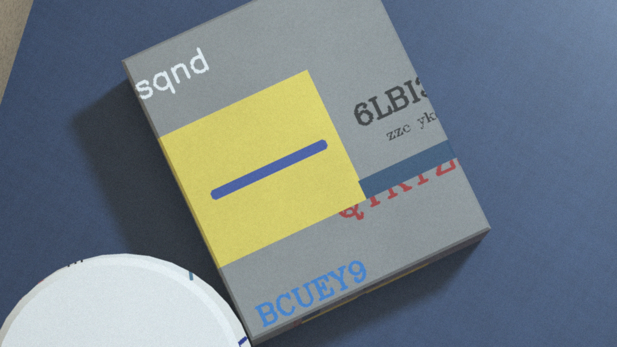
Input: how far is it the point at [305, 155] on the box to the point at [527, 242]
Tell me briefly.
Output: Estimated: 7.4 cm.
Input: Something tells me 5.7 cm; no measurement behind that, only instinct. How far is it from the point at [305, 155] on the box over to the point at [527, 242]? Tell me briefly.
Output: Around 7.4 cm.
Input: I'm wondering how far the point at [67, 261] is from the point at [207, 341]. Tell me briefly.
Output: Around 12.8 cm, point to point.
